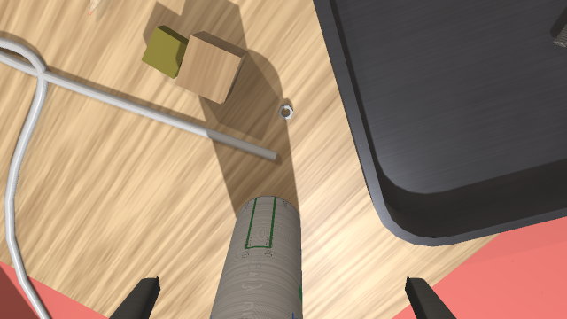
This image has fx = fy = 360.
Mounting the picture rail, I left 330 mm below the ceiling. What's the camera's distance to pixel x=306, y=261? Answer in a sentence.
The depth of pixel x=306, y=261 is 316 mm.

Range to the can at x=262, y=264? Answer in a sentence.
The distance from the camera to the can at x=262, y=264 is 211 mm.

